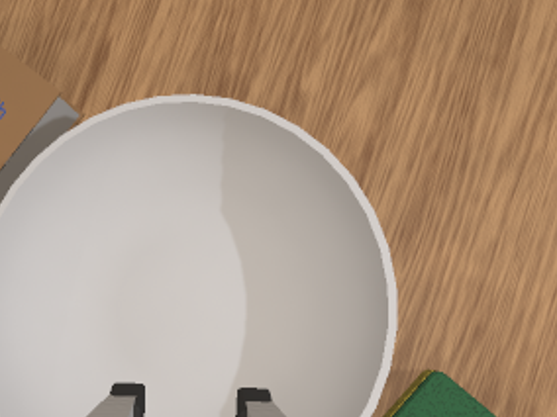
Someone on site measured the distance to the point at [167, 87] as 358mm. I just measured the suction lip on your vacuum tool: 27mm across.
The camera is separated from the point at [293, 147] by 305mm.
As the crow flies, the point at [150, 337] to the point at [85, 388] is 42mm.
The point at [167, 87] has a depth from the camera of 358mm.
